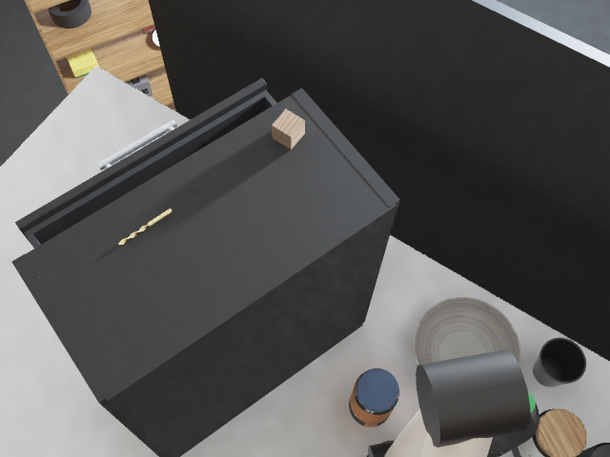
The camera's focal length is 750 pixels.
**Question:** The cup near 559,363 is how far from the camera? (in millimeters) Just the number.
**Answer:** 1345

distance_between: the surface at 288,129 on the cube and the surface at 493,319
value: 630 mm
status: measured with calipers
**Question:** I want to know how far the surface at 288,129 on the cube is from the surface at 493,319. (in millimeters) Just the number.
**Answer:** 630

